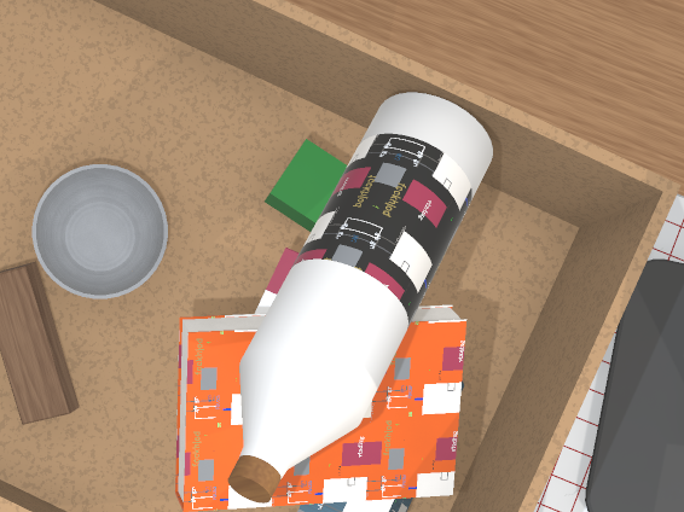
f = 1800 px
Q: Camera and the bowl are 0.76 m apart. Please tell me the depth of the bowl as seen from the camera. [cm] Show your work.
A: Depth = 76.0 cm (your figure)
There's nothing to calculate: the depth is 76.0 cm.
